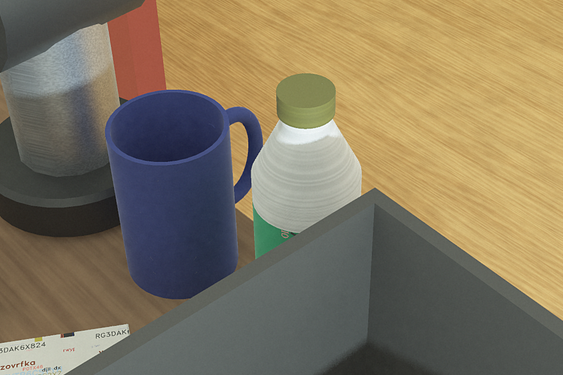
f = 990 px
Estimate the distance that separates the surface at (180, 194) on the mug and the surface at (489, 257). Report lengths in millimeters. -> 1168 mm.
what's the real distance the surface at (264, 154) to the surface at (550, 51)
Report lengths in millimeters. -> 1724 mm.
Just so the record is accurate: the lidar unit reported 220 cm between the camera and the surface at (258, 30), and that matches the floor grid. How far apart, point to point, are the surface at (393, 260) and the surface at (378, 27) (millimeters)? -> 1801 mm.
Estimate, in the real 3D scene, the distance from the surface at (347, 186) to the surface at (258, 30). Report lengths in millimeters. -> 1722 mm.
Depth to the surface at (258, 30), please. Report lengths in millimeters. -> 2200 mm.
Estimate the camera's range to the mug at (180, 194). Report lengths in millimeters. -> 571 mm.
